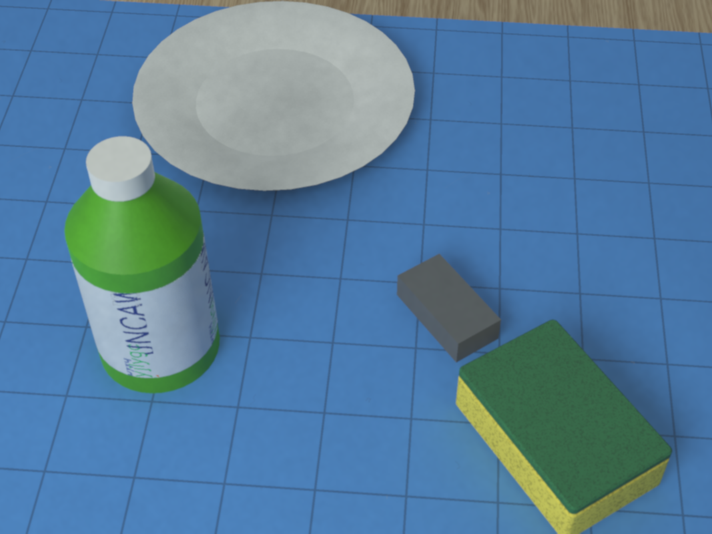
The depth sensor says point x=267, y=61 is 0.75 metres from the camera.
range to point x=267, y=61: 0.75 metres
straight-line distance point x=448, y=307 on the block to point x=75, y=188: 0.232 metres
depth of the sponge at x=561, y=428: 0.543 metres
